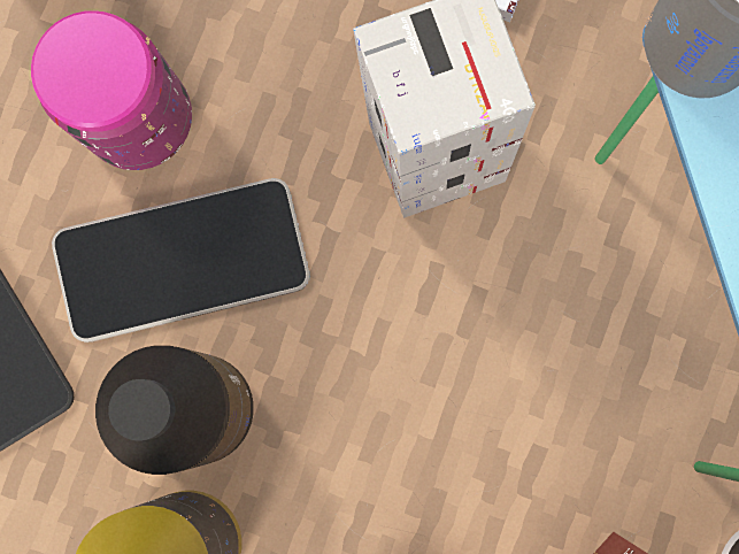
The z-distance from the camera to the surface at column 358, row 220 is 81.6 centimetres.
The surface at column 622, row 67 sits 82 centimetres from the camera.
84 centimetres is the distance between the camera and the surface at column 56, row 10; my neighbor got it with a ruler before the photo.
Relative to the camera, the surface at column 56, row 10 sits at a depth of 84 centimetres.
